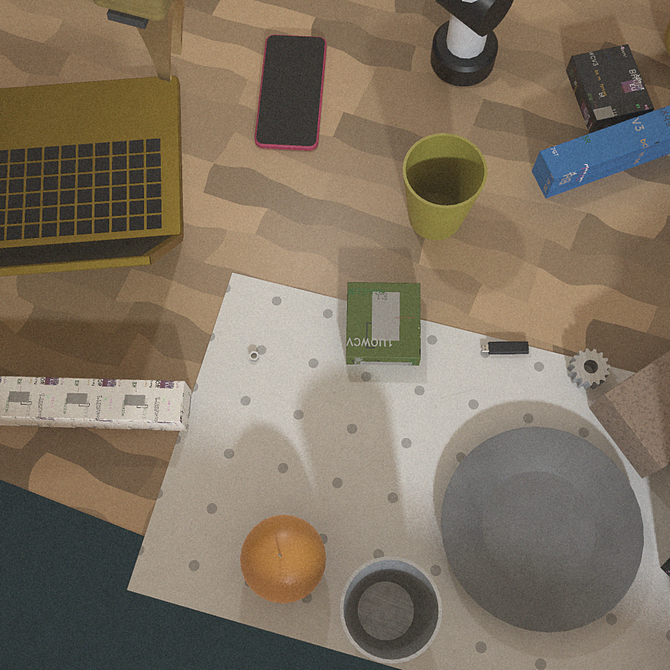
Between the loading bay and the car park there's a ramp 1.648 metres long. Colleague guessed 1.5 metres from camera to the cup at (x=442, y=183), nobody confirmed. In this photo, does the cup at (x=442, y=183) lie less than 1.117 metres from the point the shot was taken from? yes
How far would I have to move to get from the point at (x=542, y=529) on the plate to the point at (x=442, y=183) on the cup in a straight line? about 0.376 metres
